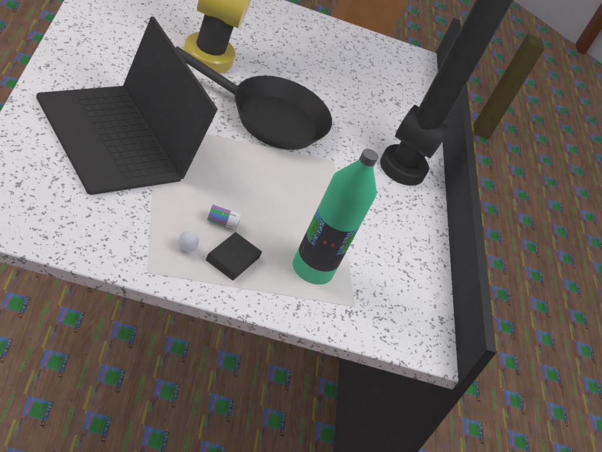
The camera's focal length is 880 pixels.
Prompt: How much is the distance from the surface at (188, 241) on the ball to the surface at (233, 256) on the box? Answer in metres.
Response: 0.09 m

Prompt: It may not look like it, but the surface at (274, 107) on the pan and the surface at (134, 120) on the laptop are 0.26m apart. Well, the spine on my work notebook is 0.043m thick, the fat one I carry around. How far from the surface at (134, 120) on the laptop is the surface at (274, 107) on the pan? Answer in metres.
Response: 0.26 m

